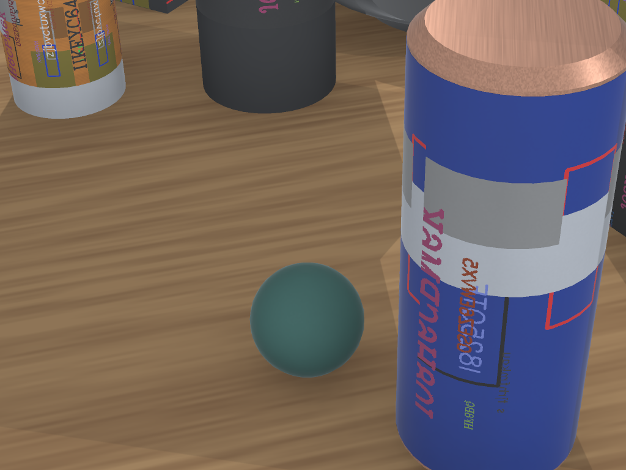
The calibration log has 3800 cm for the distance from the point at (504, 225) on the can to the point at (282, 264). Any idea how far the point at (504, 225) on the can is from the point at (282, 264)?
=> About 15.5 cm, going by the photo. Is 3800 cm a typo?
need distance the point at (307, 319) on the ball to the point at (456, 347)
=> 6.1 cm
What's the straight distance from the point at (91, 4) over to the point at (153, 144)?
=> 6.2 cm
